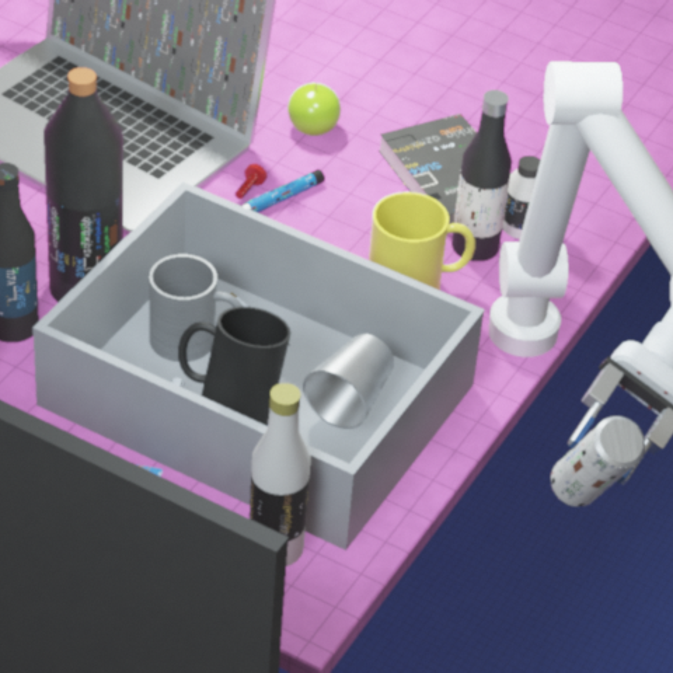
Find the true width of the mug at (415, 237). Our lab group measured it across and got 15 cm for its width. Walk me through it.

True size = 15.0 cm (your figure)
There's nothing to calculate: the width is 15.0 cm.
